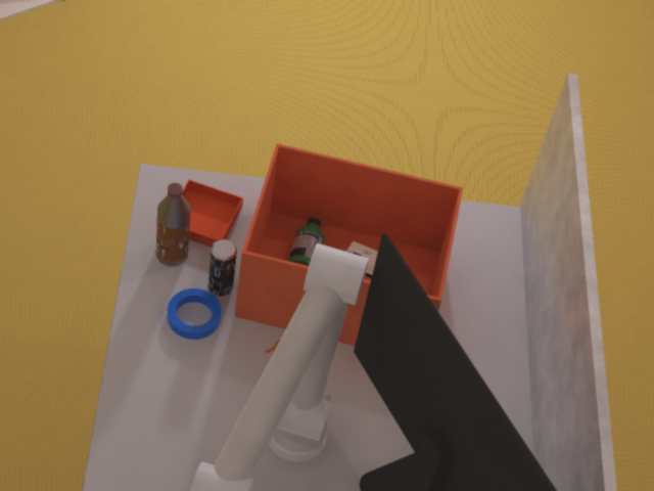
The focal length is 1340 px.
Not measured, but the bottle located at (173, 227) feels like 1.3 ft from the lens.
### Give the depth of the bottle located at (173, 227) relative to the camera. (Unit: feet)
9 ft

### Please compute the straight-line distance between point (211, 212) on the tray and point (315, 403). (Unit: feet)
2 ft

